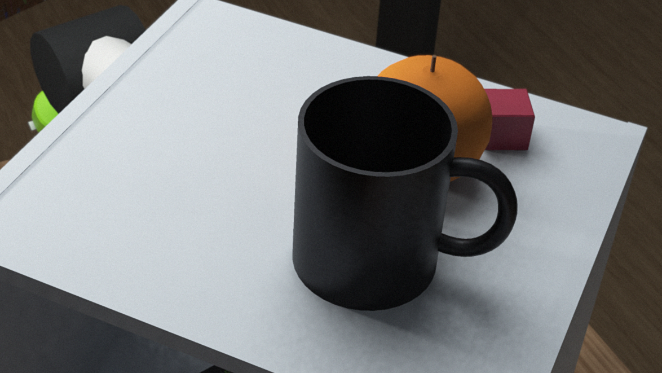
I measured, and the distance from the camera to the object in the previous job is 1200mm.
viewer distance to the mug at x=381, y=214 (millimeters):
566
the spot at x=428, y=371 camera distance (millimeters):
584
